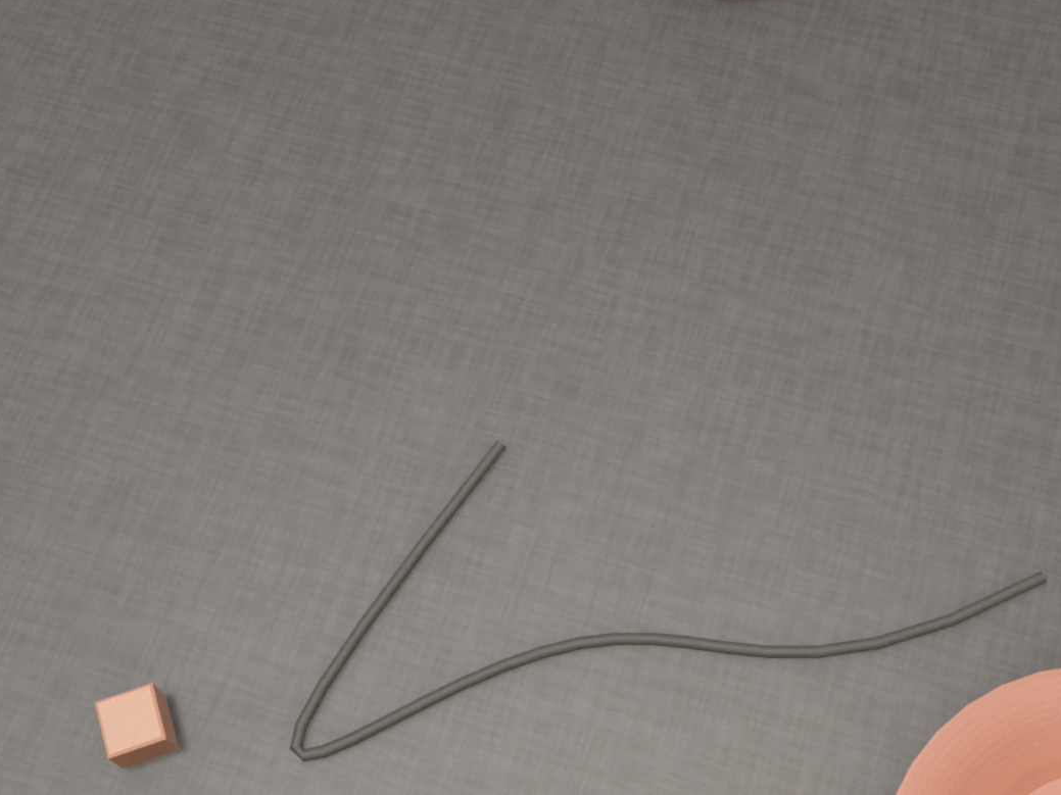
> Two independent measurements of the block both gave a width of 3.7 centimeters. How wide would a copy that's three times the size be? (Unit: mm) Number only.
111
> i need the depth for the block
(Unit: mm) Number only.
930
